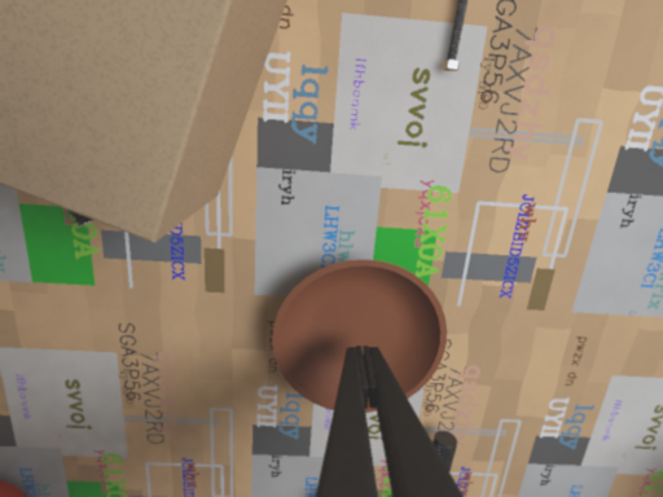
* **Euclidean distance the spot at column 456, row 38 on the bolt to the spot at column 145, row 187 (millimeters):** 129
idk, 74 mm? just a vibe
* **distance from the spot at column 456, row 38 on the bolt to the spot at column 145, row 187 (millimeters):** 129
